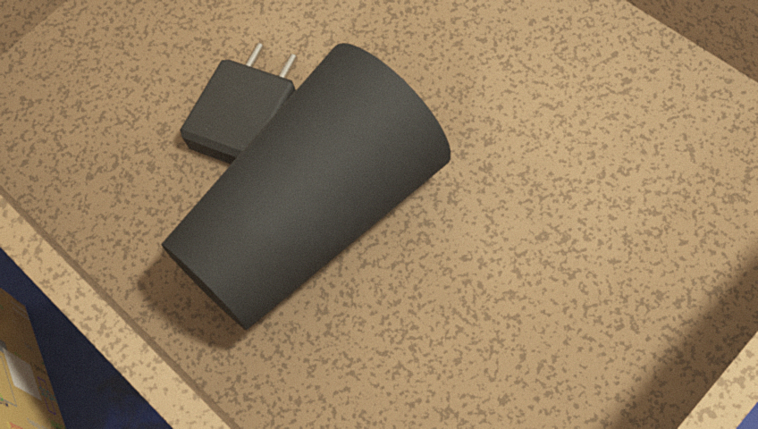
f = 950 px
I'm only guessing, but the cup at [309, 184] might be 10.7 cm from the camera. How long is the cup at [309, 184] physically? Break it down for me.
Depth: about 38.2 cm
Edge pixels: (204, 292), (409, 86)
Apparent size = sqrt((409 - 204)^2 + (292 - 86)^2) = 291 px
True size = depth * apparent size / focal length = 38.2 * 291 / 950 = 11.7 cm
